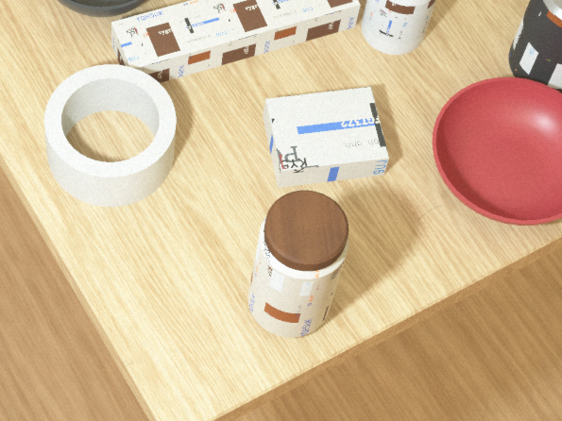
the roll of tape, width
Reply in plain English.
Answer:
About 3.9 inches.
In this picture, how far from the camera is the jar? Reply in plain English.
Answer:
39.8 inches from the camera.
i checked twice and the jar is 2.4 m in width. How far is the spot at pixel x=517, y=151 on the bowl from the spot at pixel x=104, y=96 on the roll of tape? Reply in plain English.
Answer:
~13.1 inches
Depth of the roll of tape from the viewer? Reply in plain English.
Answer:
It's about 47 inches away.
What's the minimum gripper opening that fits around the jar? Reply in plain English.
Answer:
About 2.4 inches, going by the photo. Is 2.4 m a typo?
